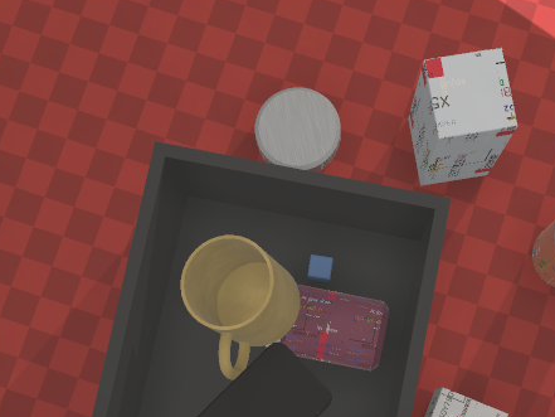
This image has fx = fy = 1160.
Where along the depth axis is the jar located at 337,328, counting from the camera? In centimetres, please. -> 106.8 centimeters.
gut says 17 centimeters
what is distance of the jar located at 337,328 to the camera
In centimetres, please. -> 106.8 centimeters.
